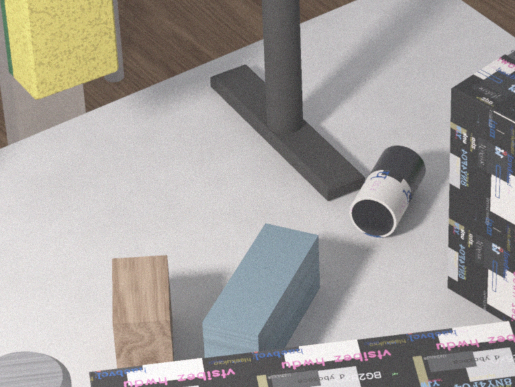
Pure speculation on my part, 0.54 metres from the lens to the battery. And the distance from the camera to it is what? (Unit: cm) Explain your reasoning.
Physical span ~ 6.8 cm
Opposite edges: (363, 232), (412, 150)
Span in pixels = sqrt((412 - 363)**2 + (232 - 150)**2) = 96 px
Focal length ~ 2290 px
Depth = focal length * physical span / span in pixels = 2290 * 6.8 / 96 = 162.2 cm
